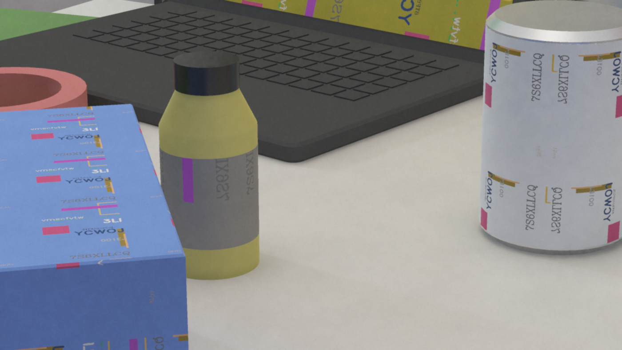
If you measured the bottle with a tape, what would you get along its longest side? Approx. 10.5 centimetres.
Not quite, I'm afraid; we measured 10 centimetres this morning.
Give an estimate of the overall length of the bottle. 10 centimetres.
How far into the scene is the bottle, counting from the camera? Approx. 64.6 centimetres.
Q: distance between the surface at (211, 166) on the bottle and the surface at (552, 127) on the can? Approx. 15.1 centimetres.
